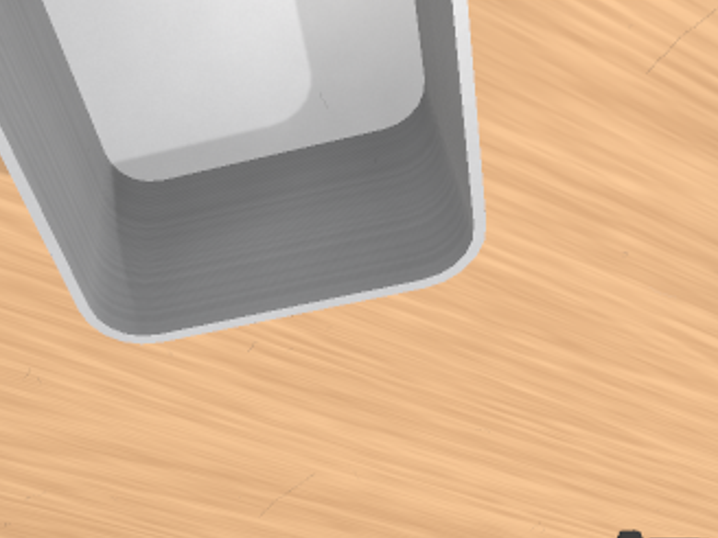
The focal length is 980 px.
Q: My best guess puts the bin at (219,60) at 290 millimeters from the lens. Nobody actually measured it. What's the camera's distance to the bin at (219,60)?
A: 238 millimeters.
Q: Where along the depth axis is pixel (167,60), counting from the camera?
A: 236 millimeters.
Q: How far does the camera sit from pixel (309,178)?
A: 247 millimeters.
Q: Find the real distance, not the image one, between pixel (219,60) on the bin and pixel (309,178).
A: 36 millimeters.
